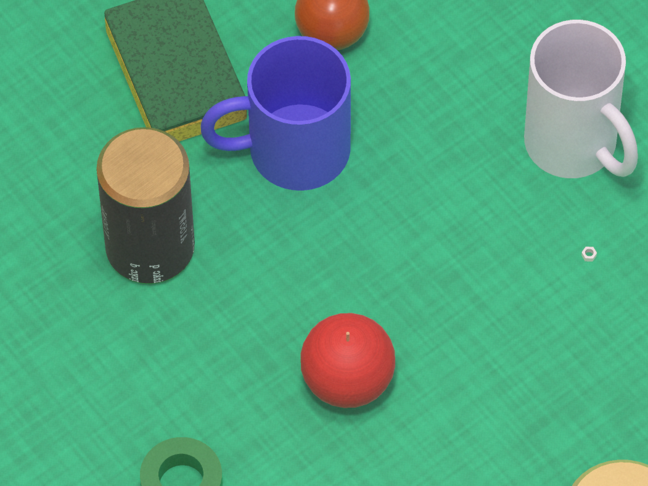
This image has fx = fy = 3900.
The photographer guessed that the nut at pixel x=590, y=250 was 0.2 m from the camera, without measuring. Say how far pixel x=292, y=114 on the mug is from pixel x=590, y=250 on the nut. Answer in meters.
0.25 m.
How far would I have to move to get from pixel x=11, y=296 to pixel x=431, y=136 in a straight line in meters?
0.34 m.
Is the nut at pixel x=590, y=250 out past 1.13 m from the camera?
Yes.
